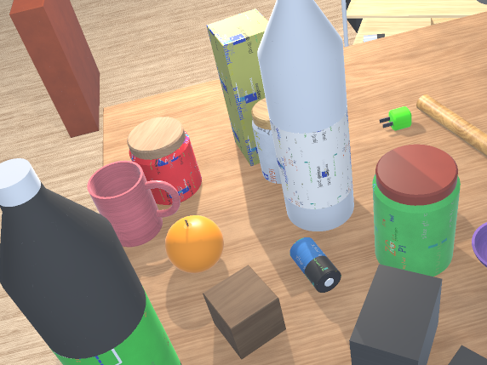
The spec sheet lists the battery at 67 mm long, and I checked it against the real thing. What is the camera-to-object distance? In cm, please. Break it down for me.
True size = 6.7 cm (from the question)
Edges: (297, 241), (333, 288)
Apparent size = sqrt((333 - 297)**2 + (288 - 241)**2) = 59 px
Focal length ~ 570 px
Depth = focal length * true size / apparent size = 570 * 6.7 / 59 = 64.7 cm
